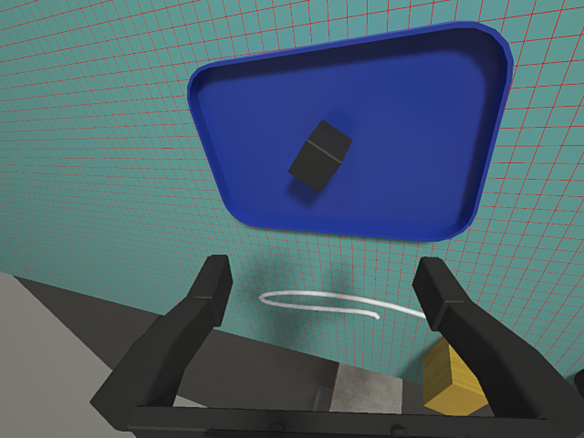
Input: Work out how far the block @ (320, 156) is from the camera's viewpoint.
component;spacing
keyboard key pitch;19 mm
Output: 218 mm
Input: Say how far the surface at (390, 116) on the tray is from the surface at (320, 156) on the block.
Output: 71 mm
